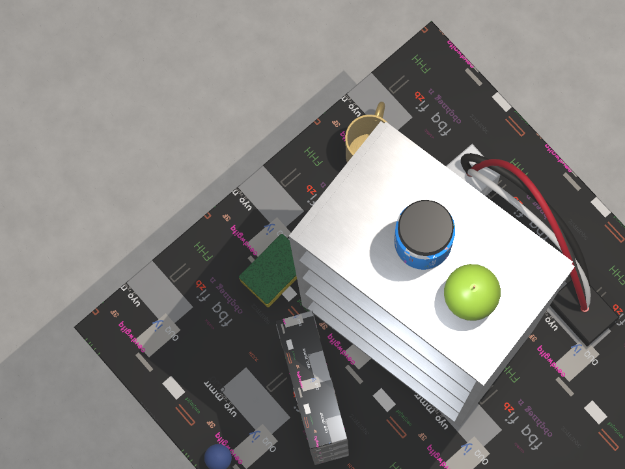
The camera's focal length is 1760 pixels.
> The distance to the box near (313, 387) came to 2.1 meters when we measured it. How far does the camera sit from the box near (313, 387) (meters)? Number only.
2.1
